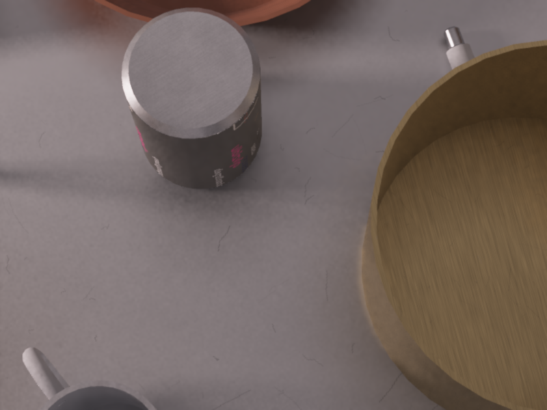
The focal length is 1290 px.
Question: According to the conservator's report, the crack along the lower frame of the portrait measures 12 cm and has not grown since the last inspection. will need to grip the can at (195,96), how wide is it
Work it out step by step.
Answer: Distance from the camera ≈ 68.8 cm
Edges: (133, 118), (259, 77)
Span in pixels = √((259 - 133)² + (118 - 77)²) = 133 px
Actual span = distance from the camera · span in pixels / focal length = 68.8 · 133 / 1290 = 7.1 cm
